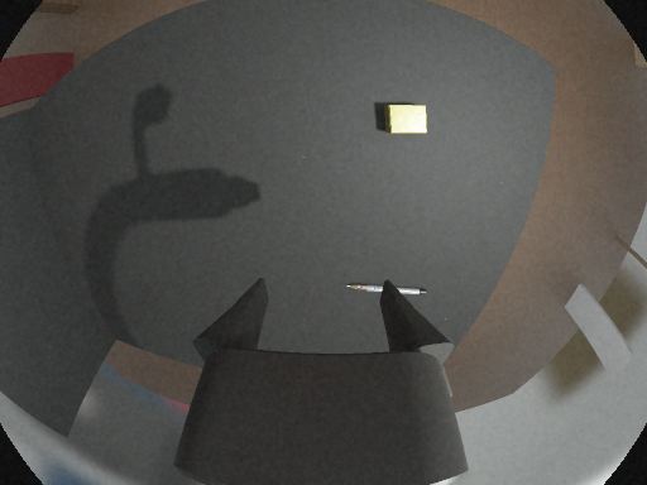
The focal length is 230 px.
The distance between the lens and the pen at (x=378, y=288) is 32.7 centimeters.
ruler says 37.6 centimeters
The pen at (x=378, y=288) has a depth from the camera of 37.6 centimeters.
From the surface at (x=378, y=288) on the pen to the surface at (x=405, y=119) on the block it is 26.5 centimeters.
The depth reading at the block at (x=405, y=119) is 22.6 centimeters.
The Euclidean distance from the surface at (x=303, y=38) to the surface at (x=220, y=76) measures 11.3 centimeters.
